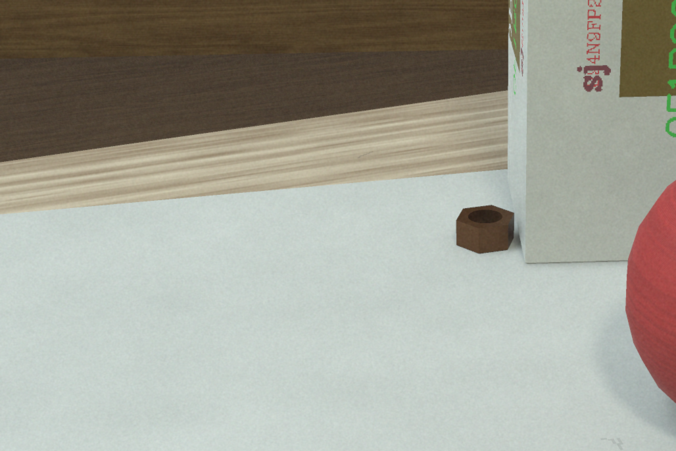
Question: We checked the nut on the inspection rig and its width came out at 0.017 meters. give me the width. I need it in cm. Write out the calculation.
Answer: Actual span ~ 1.7 cm (your figure)
So the width is 1.7 cm.
